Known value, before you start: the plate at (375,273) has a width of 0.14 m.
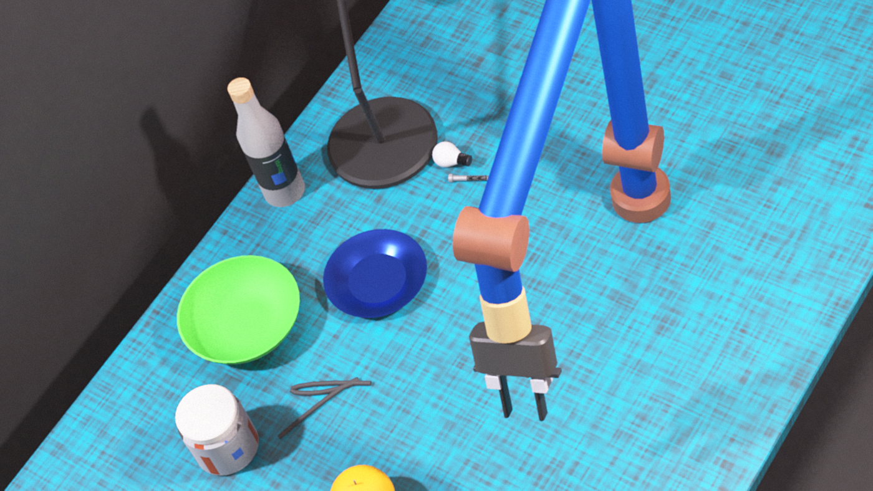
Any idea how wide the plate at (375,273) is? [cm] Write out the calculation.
Physical size = 14.0 cm (your figure)
No estimate is needed, so the answer is 14.0 cm.
